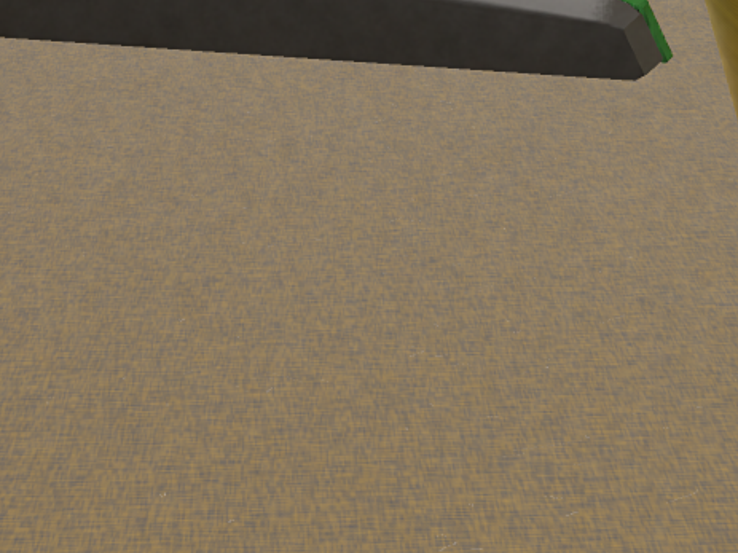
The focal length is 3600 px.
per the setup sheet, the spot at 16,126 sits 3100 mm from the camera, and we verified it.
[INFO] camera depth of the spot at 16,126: 3100 mm.
